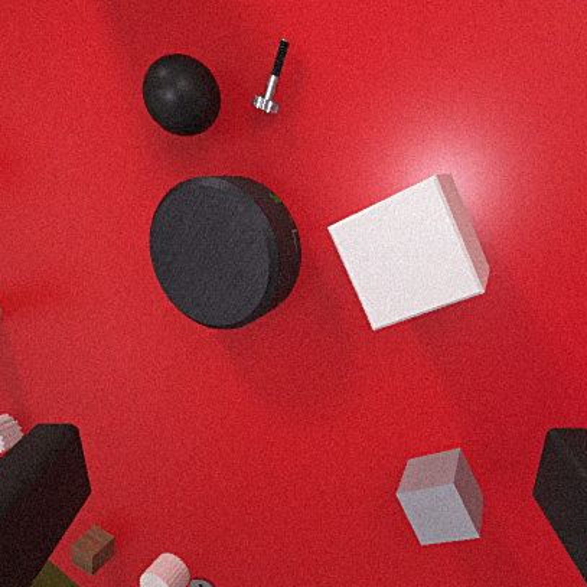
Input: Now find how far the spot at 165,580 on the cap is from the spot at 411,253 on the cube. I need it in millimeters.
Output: The spot at 411,253 on the cube and the spot at 165,580 on the cap are 346 mm apart.
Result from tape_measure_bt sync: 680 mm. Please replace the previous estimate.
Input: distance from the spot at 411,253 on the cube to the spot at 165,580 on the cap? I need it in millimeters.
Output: Measured point to point, the spot at 411,253 on the cube and the spot at 165,580 on the cap are 680 mm apart.
